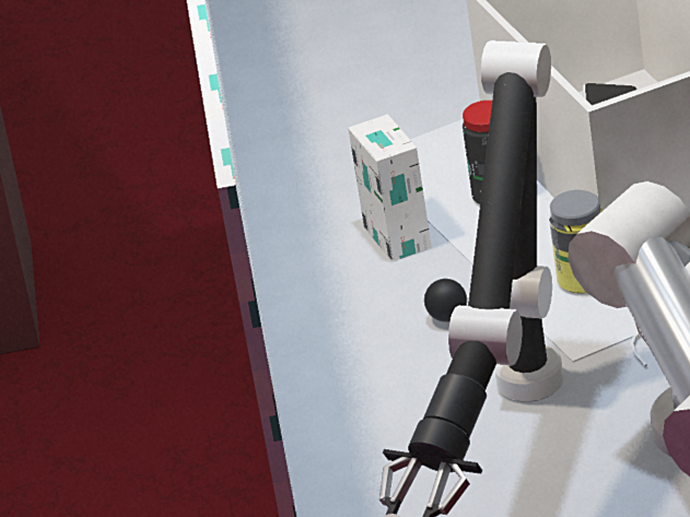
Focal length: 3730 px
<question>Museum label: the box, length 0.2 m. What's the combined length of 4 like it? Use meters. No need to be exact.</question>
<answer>0.8 m.</answer>
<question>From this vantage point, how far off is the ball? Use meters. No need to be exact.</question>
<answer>5.1 m.</answer>
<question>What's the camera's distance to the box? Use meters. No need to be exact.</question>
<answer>5.2 m.</answer>
